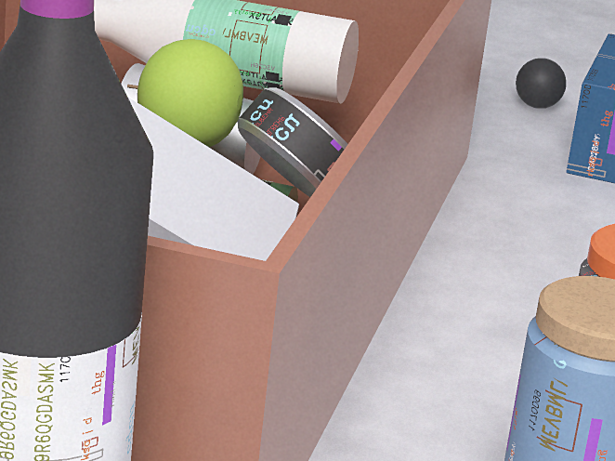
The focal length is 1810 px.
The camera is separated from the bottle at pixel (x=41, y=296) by 0.75 meters.
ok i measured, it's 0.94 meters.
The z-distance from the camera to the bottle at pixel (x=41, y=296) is 0.94 meters.
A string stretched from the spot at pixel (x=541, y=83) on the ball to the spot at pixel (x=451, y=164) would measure 0.26 meters.
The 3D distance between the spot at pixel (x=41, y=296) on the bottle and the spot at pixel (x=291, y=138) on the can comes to 0.53 meters.
